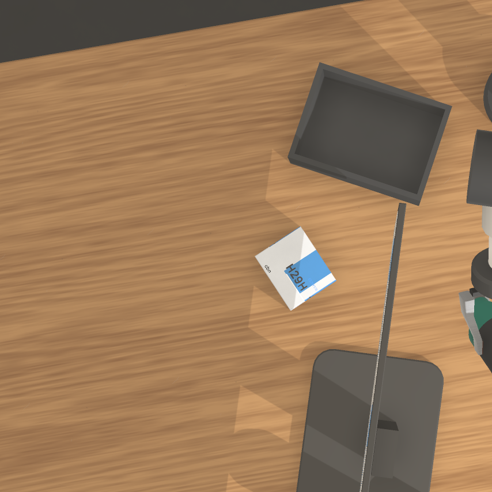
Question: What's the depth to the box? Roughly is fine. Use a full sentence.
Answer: Relative to the camera, the box sits at a depth of 2.6 m.

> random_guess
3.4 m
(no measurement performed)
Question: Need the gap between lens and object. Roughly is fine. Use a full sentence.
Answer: The depth at the box is 2.6 m.

